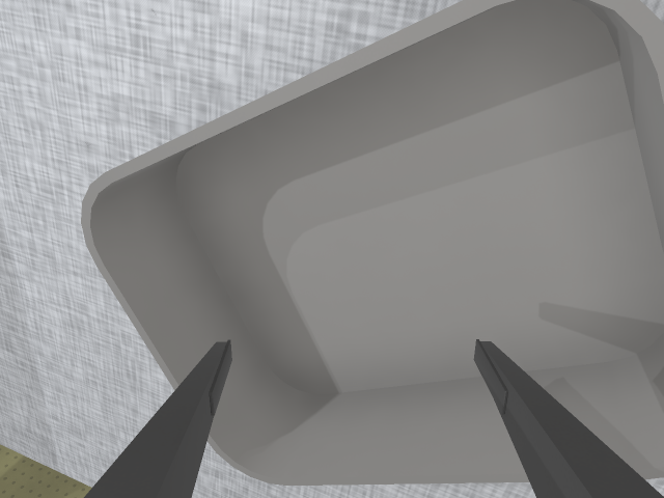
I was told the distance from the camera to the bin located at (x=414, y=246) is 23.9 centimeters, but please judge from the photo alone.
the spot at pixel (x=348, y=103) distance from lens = 23.5 centimeters
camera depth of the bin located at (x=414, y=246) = 25.6 centimeters
